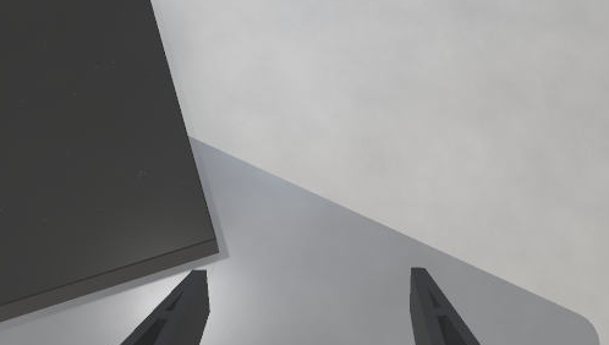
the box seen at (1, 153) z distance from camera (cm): 30.6
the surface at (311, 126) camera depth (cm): 37.7
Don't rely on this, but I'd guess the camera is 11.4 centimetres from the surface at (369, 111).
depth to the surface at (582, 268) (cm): 36.7
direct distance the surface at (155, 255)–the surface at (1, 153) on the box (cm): 9.8
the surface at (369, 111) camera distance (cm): 38.5
